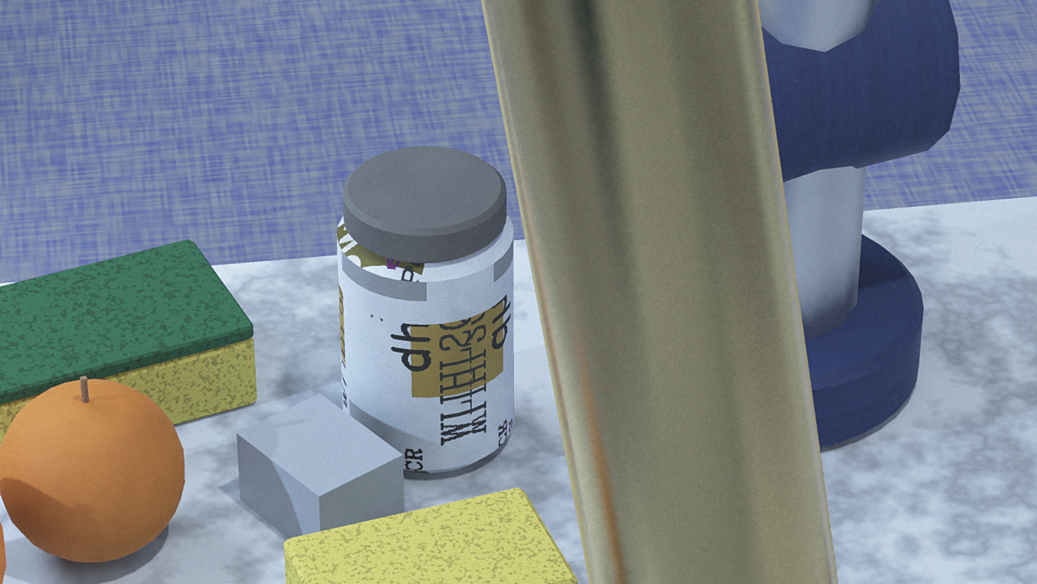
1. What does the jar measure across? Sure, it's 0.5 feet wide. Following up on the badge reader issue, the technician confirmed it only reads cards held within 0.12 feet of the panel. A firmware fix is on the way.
0.5 feet
